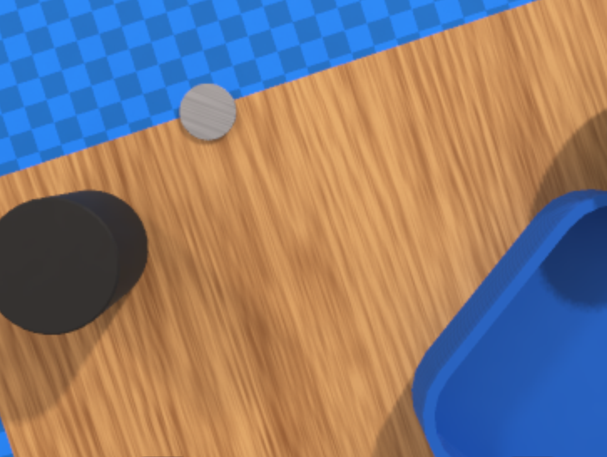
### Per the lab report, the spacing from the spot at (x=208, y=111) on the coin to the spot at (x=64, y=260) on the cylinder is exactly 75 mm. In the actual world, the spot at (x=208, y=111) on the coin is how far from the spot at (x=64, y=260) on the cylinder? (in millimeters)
75 mm

